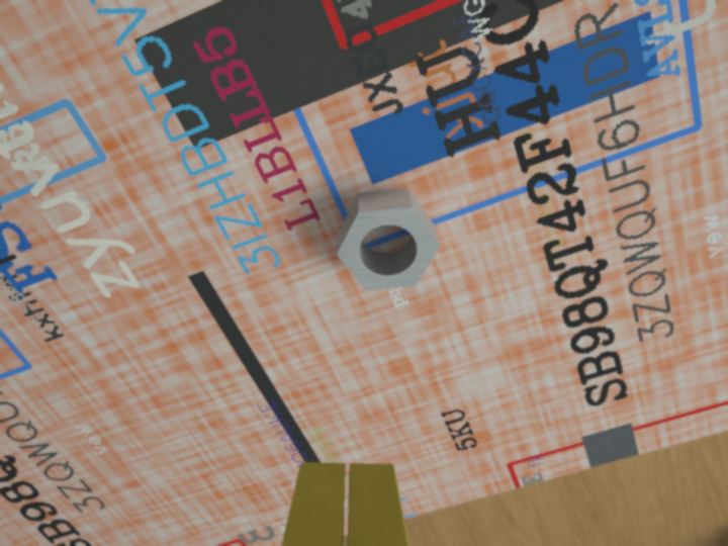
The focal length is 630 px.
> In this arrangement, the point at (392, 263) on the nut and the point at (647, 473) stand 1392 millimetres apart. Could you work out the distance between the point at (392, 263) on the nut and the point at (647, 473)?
1392 millimetres
